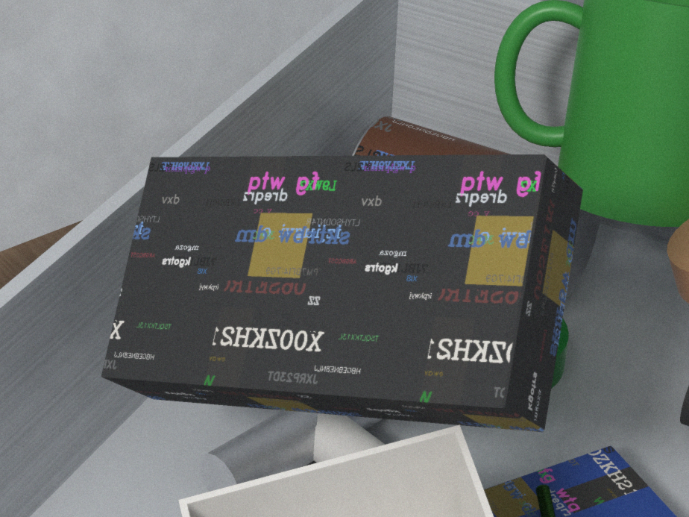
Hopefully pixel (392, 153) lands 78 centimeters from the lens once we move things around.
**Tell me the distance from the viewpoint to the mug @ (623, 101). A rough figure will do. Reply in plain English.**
Relative to the camera, the mug @ (623, 101) sits at a depth of 79 centimeters.

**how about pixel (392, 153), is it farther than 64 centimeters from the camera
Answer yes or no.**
yes

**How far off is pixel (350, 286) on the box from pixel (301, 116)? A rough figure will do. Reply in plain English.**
The segment joining pixel (350, 286) on the box and pixel (301, 116) has a length of 25 centimeters.

